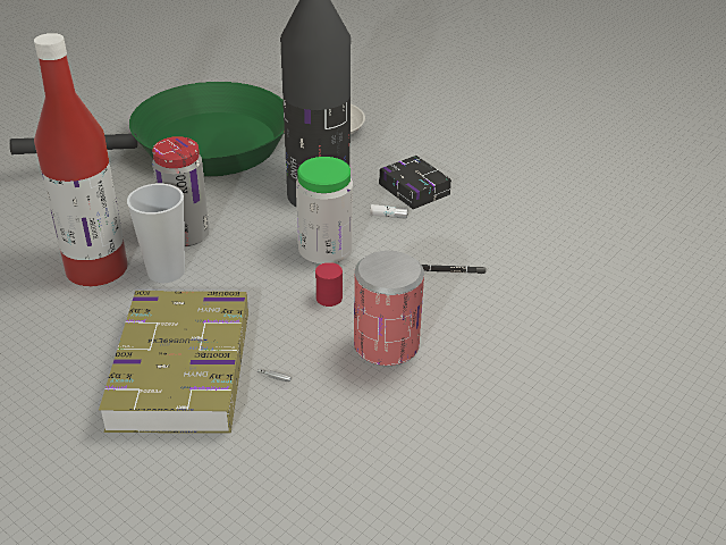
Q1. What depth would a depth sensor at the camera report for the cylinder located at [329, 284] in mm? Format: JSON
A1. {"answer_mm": 1052}

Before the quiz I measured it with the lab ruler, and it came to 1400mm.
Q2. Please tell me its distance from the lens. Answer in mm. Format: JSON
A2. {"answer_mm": 1400}

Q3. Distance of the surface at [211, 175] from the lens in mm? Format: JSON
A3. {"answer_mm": 1724}

